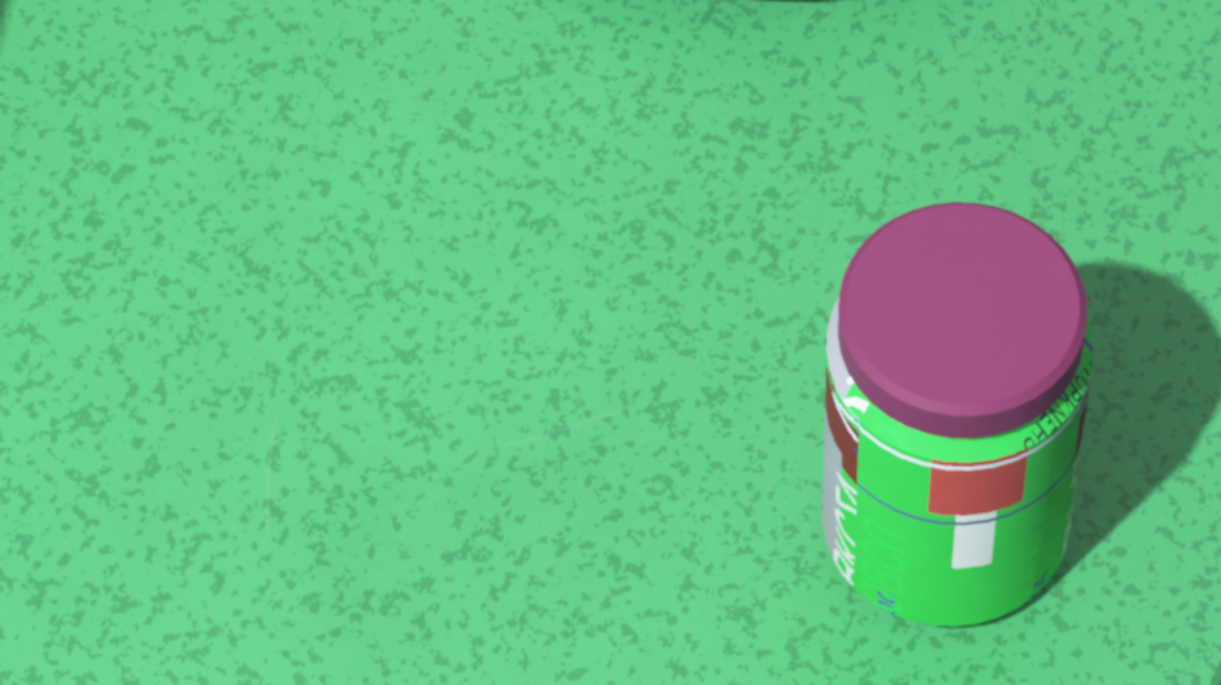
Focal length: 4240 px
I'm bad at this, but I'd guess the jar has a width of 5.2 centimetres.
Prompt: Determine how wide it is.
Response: 6.3 centimetres

